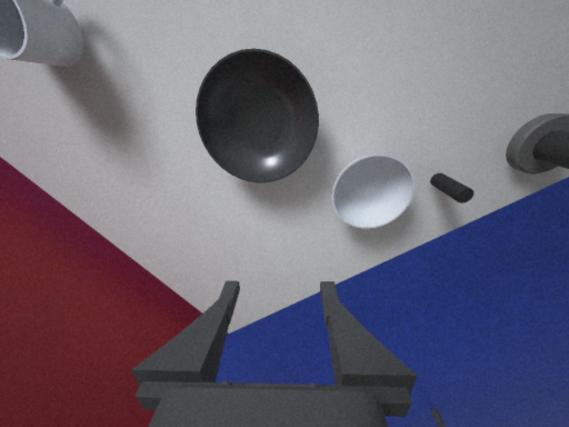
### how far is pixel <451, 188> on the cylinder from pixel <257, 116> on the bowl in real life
~32.4 cm

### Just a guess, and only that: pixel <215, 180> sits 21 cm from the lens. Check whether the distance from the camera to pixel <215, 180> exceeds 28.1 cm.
yes

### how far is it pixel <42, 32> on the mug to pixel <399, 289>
~181 cm

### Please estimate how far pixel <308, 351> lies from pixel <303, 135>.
~205.8 cm

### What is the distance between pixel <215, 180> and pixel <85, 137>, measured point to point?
~23.6 cm

